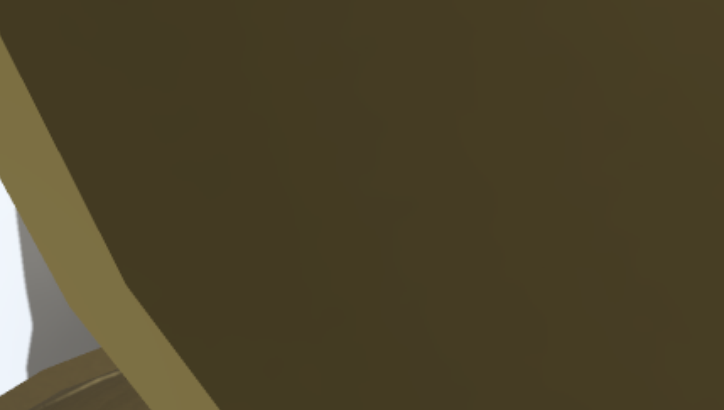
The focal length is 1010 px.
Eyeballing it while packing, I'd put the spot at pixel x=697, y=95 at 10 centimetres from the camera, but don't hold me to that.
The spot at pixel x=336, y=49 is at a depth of 7 centimetres.
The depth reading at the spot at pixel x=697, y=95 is 9.4 centimetres.
